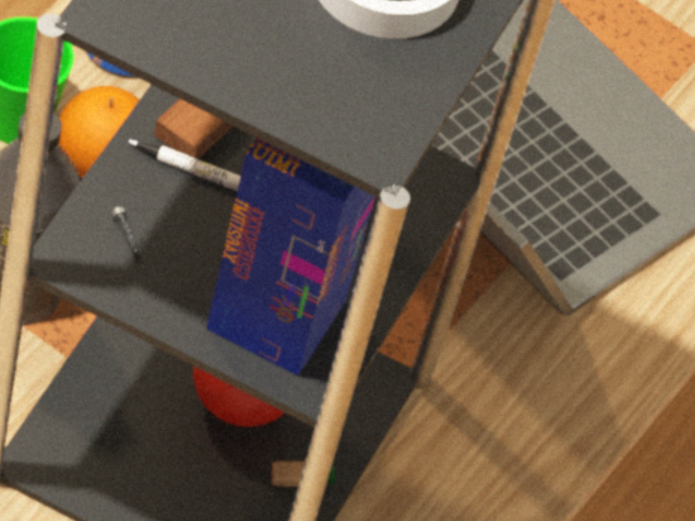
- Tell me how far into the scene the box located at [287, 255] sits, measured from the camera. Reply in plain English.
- The camera is separated from the box located at [287, 255] by 2.13 m.
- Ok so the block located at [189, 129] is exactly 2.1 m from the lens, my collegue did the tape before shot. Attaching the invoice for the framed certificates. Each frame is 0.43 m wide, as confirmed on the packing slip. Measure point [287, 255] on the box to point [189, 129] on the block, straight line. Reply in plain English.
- Point [287, 255] on the box and point [189, 129] on the block are 0.19 m apart.
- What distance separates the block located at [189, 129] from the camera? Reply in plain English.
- The block located at [189, 129] has a depth from the camera of 2.1 m.
